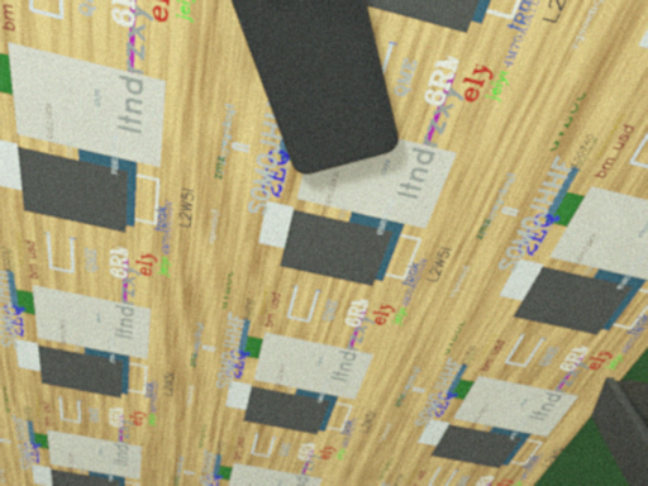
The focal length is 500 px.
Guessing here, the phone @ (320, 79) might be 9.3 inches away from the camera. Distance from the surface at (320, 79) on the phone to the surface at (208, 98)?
2.8 inches
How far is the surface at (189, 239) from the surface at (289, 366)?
5.6 inches
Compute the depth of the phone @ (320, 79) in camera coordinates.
11.3 inches
